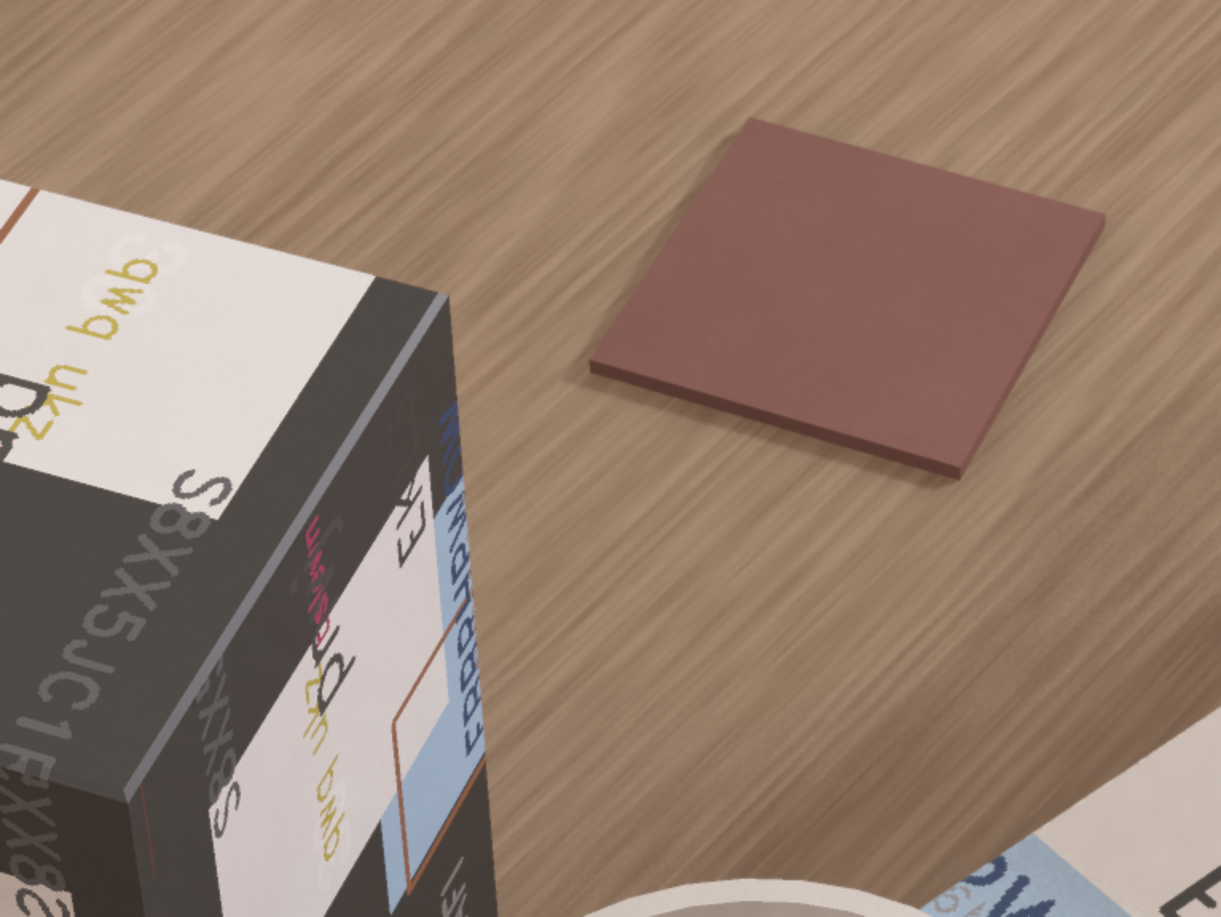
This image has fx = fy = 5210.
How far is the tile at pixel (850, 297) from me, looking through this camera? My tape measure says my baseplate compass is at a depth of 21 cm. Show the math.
Actual size ≈ 5.7 cm
Edges: (667, 241), (1035, 348)
Size in the image = √((1035 - 667)² + (348 - 241)²) = 383 px
Distance from the camera = focal length × actual size / size in the image = 5210 × 5.7 / 383 = 77.5 cm
